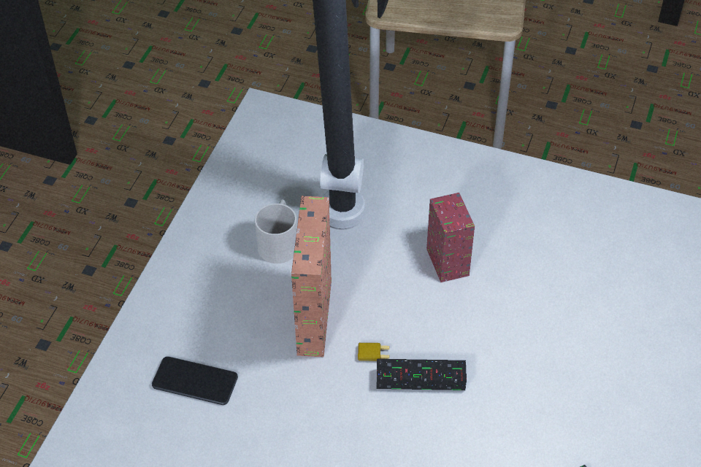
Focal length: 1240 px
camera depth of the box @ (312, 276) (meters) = 2.27
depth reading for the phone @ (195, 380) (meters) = 2.43
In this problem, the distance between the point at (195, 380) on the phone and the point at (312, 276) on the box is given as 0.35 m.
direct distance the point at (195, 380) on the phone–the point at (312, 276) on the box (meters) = 0.35
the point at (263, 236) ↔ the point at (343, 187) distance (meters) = 0.2
